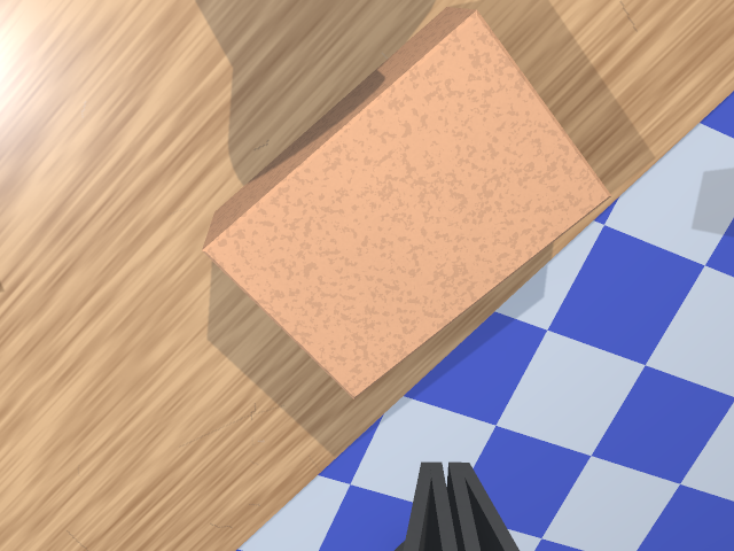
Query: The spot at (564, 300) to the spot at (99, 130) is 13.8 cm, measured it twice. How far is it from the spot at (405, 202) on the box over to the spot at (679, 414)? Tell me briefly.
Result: I get 13.3 cm.
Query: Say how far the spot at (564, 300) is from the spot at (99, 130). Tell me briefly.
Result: Straight line: 13.8 cm.
